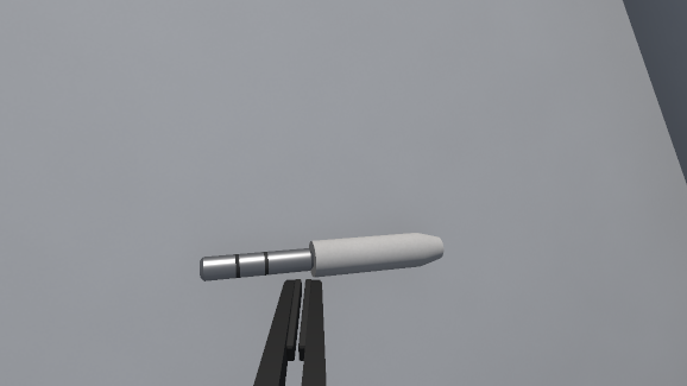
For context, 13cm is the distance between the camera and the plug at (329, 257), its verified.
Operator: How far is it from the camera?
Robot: 13cm.
